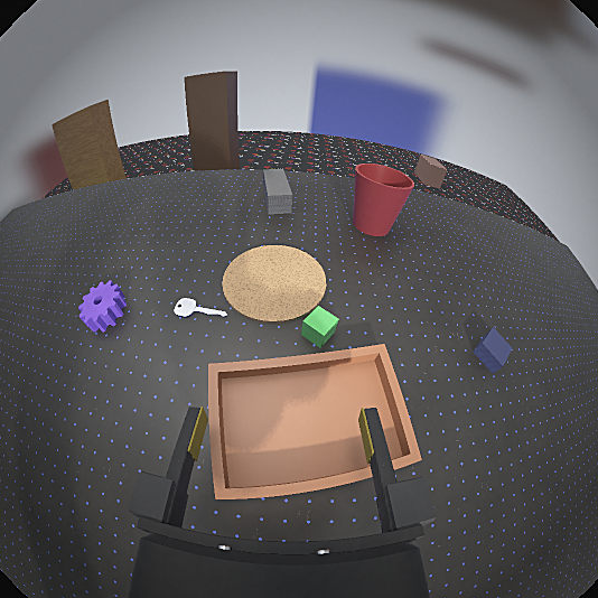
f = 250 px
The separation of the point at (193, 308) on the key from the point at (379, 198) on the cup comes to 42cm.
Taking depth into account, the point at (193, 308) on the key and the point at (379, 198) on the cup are 42cm apart.
